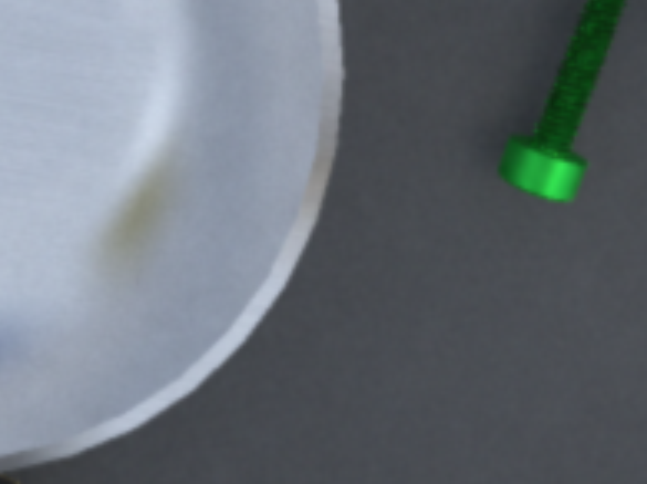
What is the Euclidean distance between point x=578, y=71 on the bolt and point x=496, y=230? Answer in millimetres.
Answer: ~36 millimeters
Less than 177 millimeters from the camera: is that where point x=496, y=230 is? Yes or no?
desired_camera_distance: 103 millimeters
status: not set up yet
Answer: no
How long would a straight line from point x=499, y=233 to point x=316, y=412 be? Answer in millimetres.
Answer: ~52 millimeters
